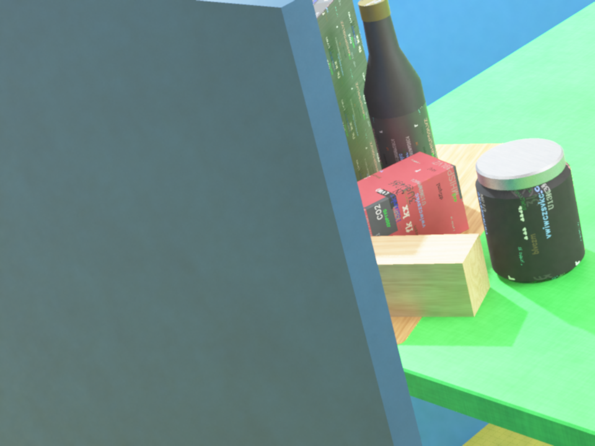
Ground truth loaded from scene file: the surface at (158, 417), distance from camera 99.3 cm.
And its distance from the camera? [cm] 99.3
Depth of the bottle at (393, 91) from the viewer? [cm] 143.5
